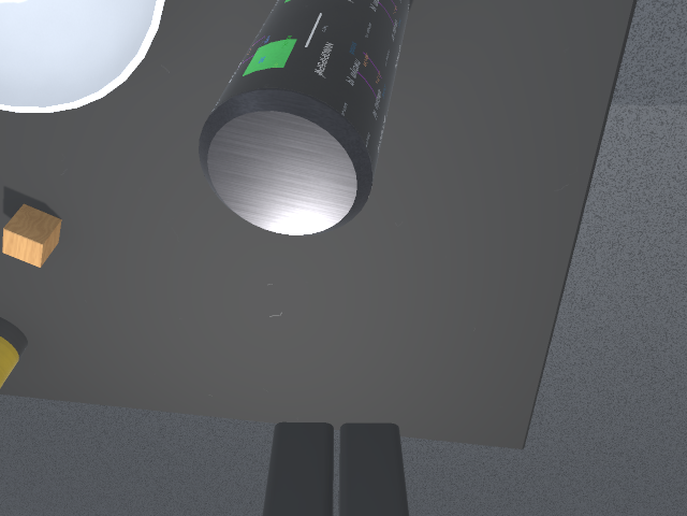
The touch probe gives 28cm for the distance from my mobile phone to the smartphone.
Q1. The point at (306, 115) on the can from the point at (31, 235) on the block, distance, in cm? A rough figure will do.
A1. 30cm

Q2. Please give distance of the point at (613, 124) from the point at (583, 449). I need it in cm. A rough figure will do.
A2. 109cm

